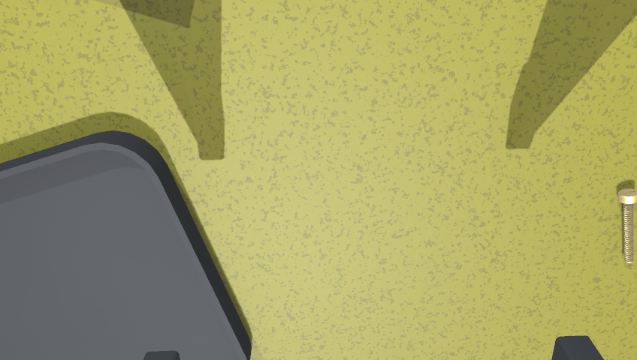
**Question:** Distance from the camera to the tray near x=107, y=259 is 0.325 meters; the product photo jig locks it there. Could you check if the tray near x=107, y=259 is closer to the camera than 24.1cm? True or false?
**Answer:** false

